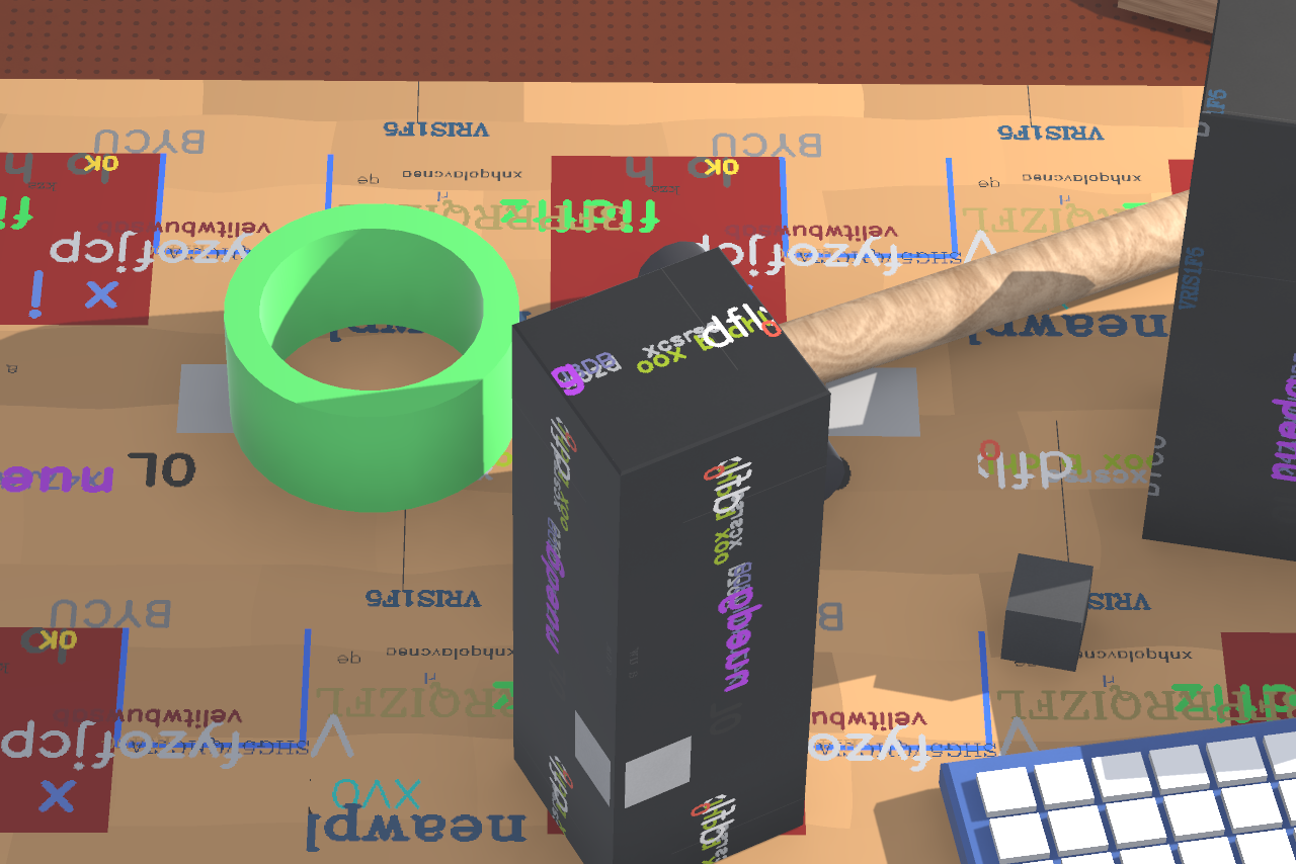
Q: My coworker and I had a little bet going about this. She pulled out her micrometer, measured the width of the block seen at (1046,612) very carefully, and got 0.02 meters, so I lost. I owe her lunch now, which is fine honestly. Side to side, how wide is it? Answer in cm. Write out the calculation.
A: Physical span = 2.0 cm (given)
So the width is 2.0 cm.
